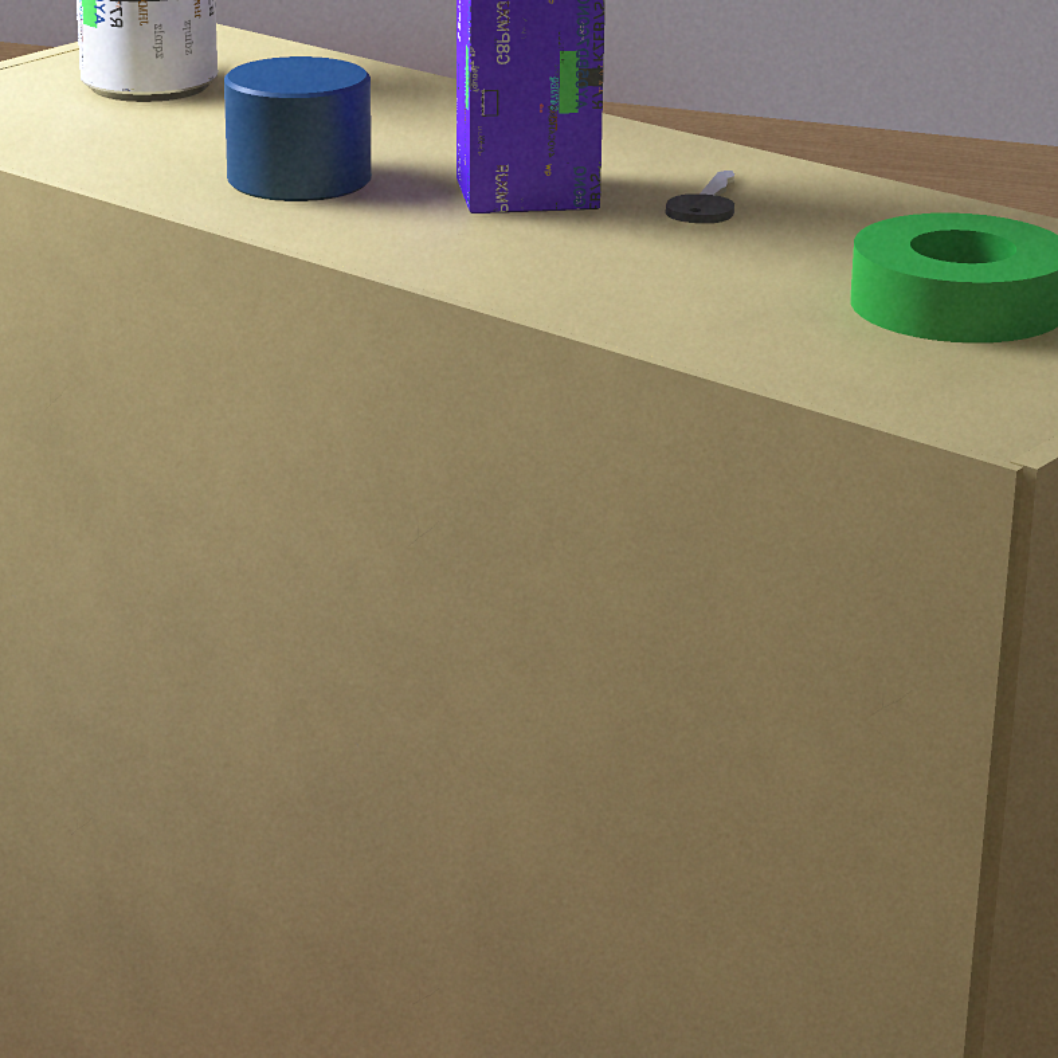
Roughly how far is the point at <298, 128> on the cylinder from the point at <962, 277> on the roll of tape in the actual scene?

24.1 cm

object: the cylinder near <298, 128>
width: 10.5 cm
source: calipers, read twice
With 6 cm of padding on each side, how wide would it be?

22.5 cm

